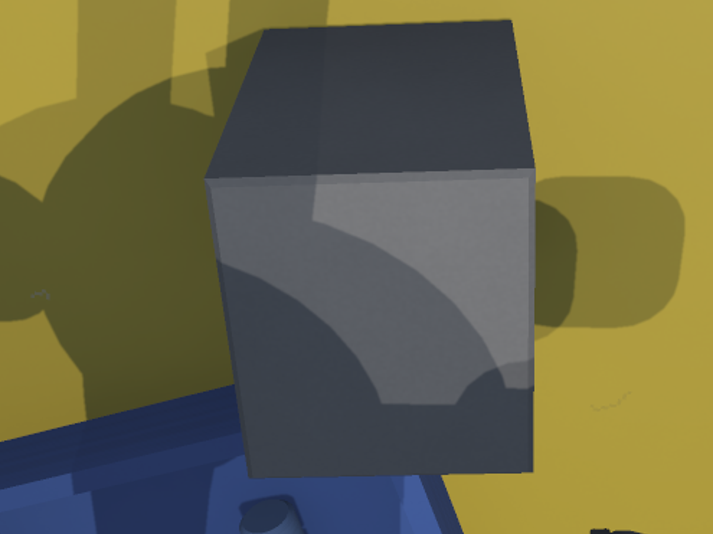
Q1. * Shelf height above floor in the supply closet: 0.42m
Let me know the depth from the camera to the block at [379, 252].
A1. 0.14m or so.

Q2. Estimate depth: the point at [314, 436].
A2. 0.16m or so.

